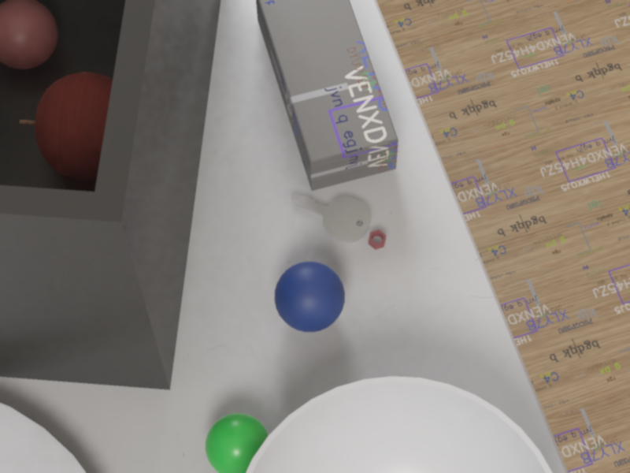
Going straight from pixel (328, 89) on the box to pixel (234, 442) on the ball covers 8.6 inches.
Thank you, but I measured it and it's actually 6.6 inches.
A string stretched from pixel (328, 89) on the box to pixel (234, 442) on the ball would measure 6.6 inches.
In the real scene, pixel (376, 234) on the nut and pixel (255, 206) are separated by 2.2 inches, point to point.
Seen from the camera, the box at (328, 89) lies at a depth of 27.6 inches.
